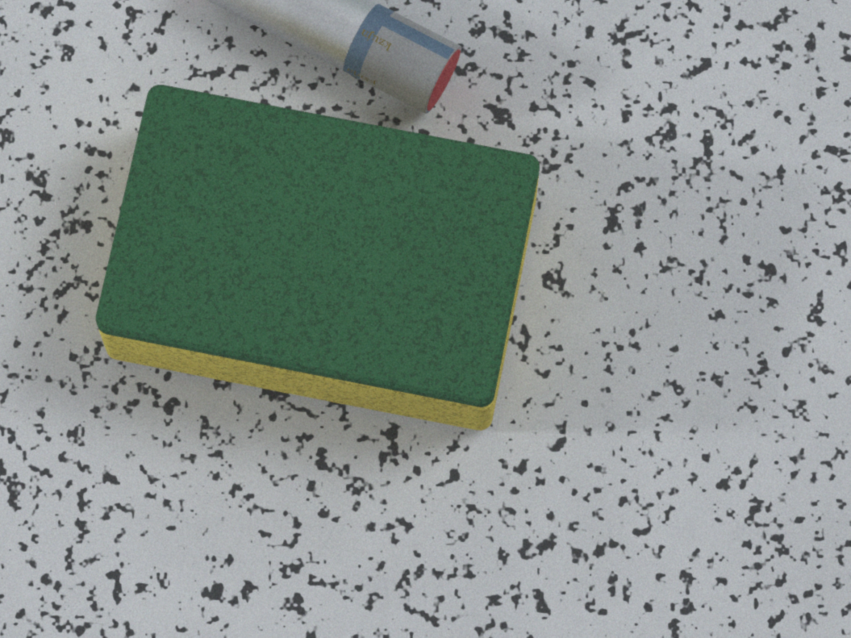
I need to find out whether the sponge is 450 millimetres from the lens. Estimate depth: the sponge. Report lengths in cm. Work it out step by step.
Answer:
Actual span ≈ 7.5 cm
Endpoints: (289, 392), (343, 119)
Span in the image = √((343 - 289)² + (392 - 119)²) = 278 px
Focal length ≈ 3460 px
Distance from the camera = focal length × actual span / span in the image = 3460 × 7.5 / 278 = 93.3 cm
